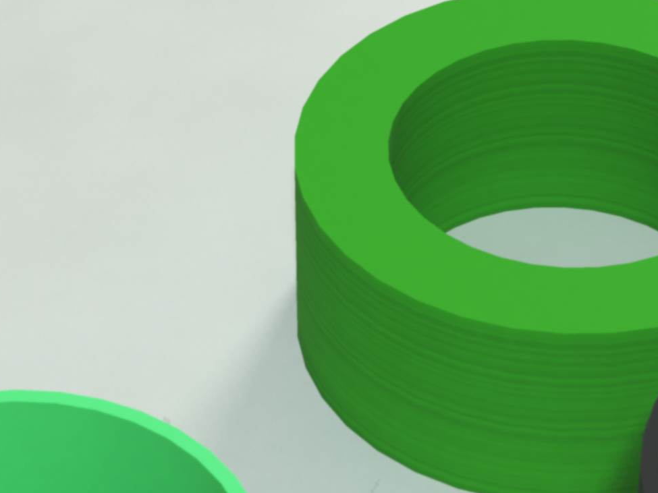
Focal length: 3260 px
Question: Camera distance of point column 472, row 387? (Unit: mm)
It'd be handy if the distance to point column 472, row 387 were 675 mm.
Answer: About 657mm.

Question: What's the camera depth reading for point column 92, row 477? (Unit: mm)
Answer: About 589mm.

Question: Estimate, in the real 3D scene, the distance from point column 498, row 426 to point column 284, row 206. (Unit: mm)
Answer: About 106mm.

